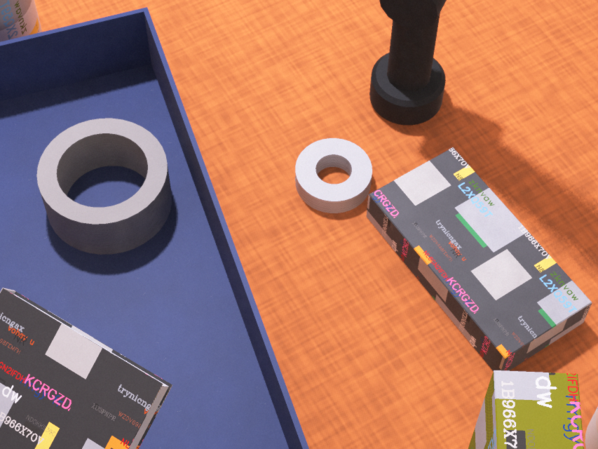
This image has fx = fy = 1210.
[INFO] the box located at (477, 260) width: 9.7 cm
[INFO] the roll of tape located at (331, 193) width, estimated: 6.6 cm
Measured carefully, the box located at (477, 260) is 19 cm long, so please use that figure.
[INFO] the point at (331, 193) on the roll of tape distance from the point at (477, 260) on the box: 14.3 cm
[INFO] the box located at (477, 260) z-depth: 99.8 cm
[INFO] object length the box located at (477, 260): 19 cm
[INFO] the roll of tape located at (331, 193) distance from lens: 105 cm
